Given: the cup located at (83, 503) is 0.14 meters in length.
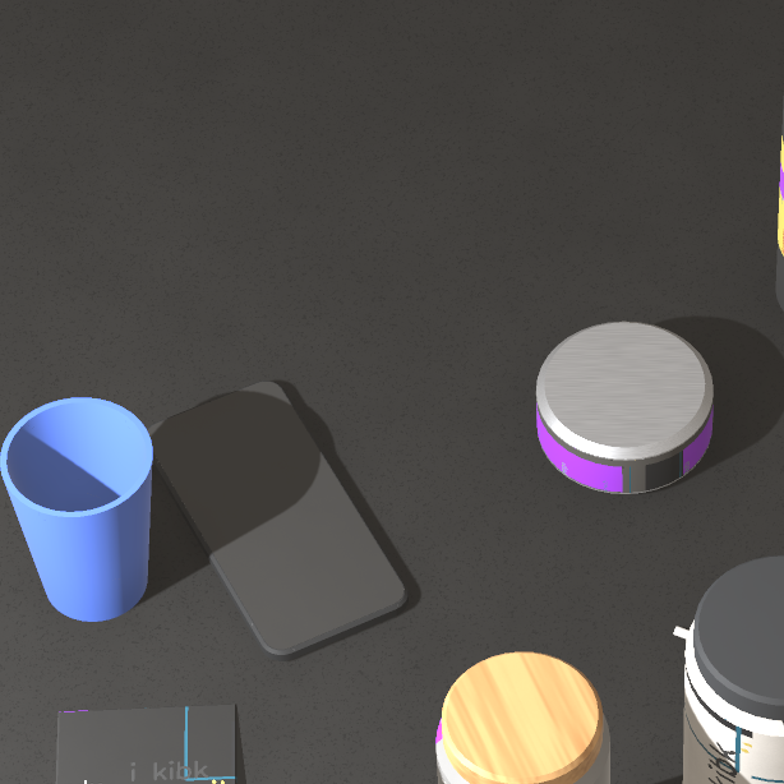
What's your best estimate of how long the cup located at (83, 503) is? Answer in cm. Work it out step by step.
Actual size ~ 14.0 cm, as given
So the length is 14.0 cm.
